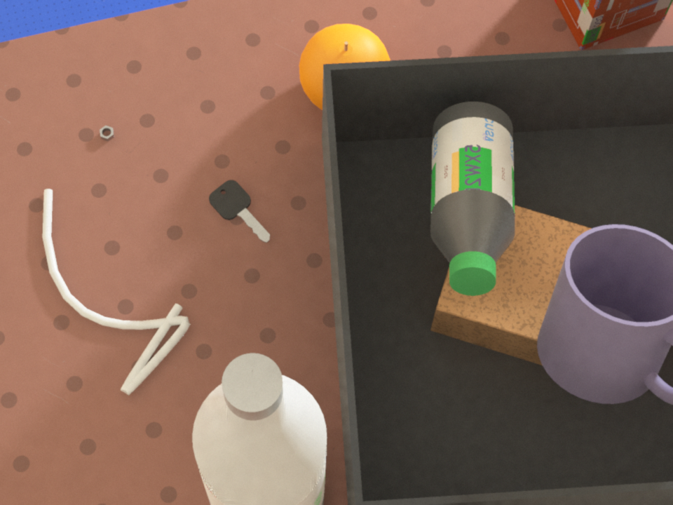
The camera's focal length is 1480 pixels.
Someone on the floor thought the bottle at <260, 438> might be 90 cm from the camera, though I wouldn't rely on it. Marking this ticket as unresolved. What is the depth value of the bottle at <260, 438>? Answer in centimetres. 77.2
